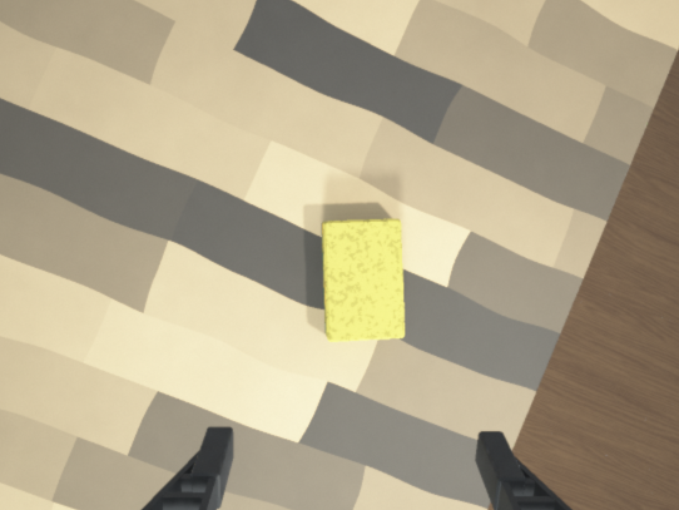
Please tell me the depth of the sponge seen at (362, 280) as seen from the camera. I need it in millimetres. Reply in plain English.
The camera sees the sponge seen at (362, 280) at a depth of 416 millimetres.
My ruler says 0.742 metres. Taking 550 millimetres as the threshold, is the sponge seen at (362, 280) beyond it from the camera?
yes
